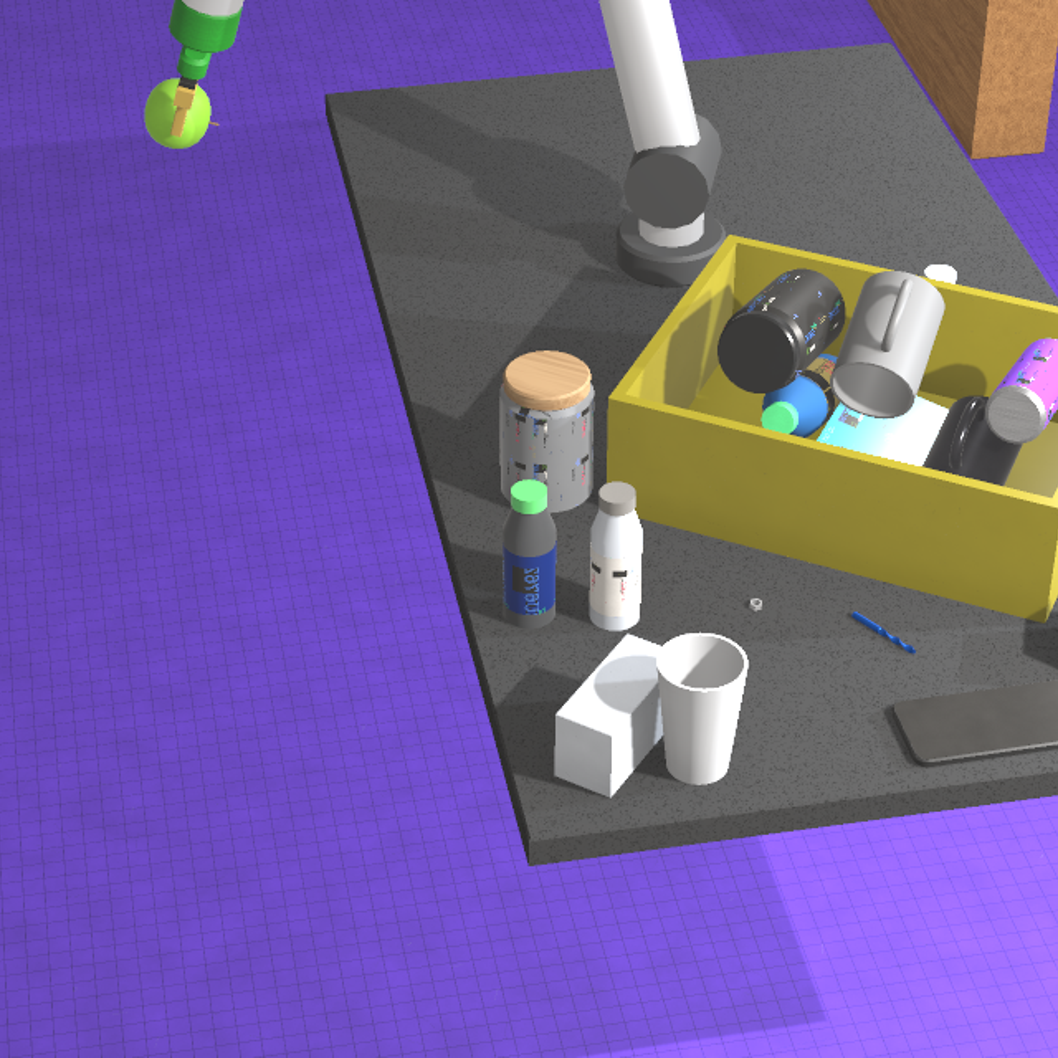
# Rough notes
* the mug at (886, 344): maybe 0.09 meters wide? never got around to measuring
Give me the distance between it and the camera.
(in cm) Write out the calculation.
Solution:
True size ~ 7.4 cm
Edge pixels: (847, 331), (927, 357)
Size in pixels = sqrt((927 - 847)**2 + (357 - 331)**2) = 84 px
Focal length ~ 2660 px
Distance = focal length * true size / size in pixels = 2660 * 7.4 / 84 = 234.3 cm
